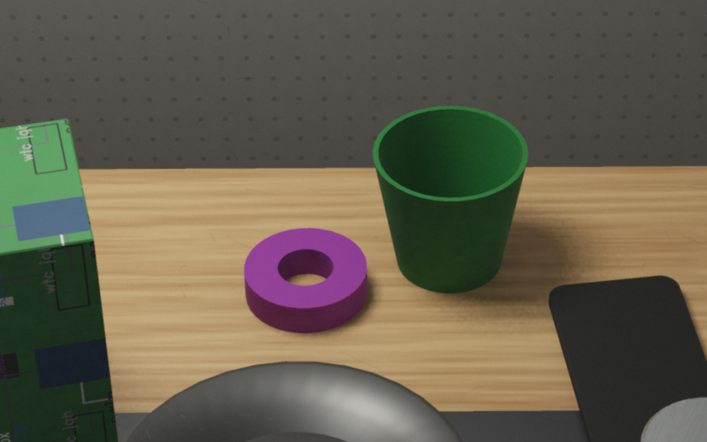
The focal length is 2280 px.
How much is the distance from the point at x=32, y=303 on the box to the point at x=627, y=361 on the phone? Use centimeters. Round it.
34 cm
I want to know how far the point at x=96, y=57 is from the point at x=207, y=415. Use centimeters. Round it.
44 cm
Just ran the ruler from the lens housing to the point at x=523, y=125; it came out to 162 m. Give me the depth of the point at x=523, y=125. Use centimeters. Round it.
162 m can't be right. It looks like about 162 cm.
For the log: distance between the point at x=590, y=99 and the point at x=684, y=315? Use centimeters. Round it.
35 cm
